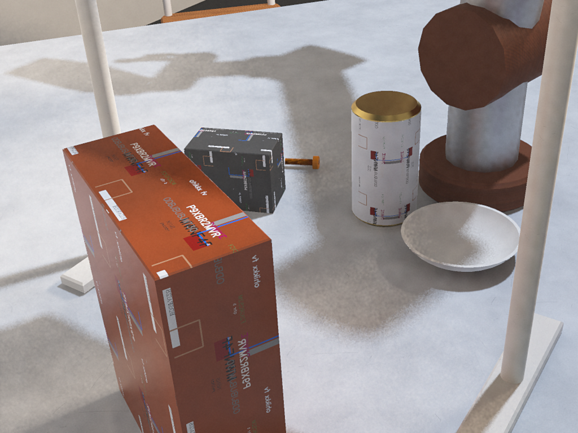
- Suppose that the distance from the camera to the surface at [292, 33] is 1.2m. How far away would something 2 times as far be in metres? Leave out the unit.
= 2.4
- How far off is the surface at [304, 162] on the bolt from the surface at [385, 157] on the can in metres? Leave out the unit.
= 0.161
